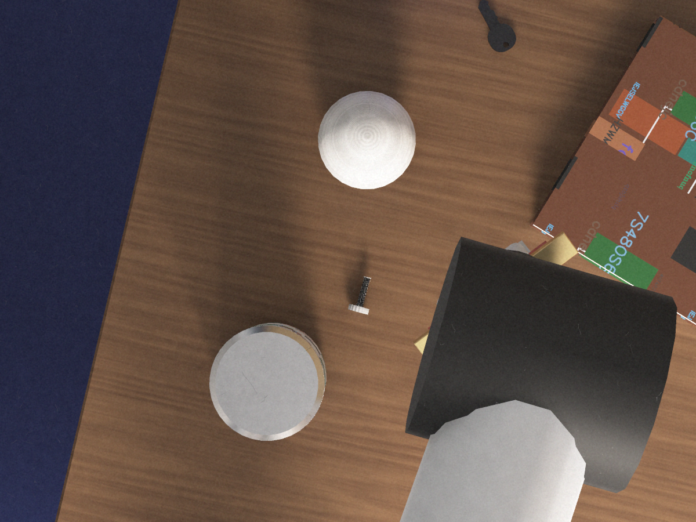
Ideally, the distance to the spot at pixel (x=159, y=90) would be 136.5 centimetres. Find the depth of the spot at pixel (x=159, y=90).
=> Roughly 133.9 centimetres.
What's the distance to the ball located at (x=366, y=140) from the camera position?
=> Roughly 127.2 centimetres.
